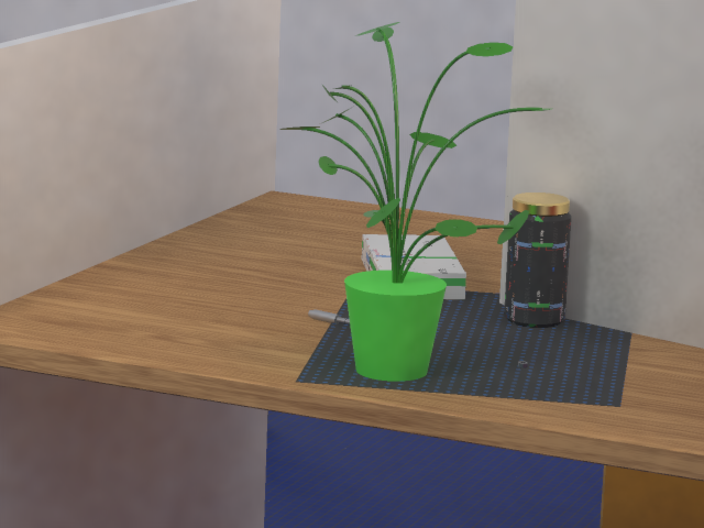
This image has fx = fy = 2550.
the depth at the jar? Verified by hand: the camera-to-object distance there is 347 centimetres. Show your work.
Distance from the camera: about 347.0 cm (from the question)
No estimate is needed, so the answer is 347.0 cm.
